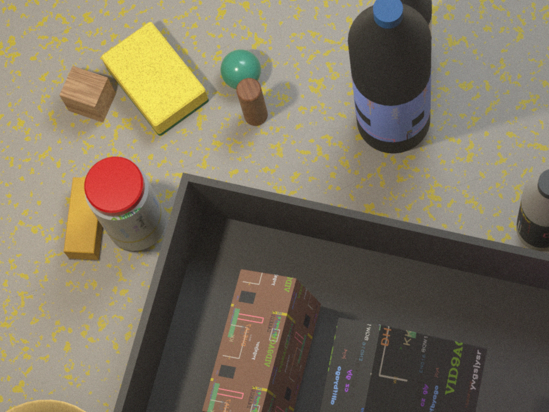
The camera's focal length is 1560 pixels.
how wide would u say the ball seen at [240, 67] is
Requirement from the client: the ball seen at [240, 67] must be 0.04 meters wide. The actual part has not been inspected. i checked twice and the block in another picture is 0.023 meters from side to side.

0.05 meters

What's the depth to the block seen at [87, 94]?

1.83 meters

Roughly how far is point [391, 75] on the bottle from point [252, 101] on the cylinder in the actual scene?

0.23 meters

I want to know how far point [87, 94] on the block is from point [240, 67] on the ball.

0.18 meters

